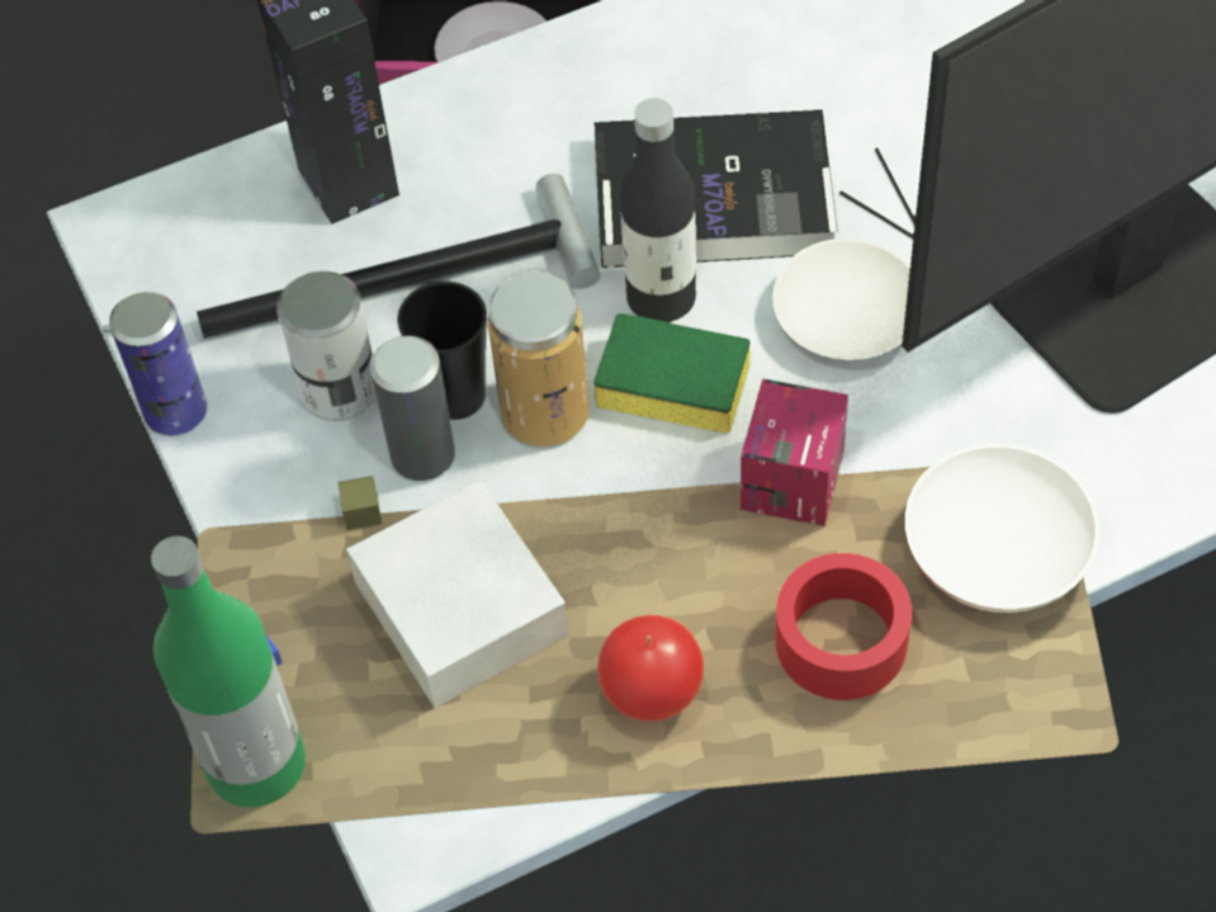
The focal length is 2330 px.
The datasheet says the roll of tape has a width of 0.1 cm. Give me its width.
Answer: That 0.1 cm doesn't fit this picture. I'd estimate 0.1 m.
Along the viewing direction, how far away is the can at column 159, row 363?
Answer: 1.83 m
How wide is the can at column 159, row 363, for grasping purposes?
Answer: 0.05 m
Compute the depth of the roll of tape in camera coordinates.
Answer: 1.81 m
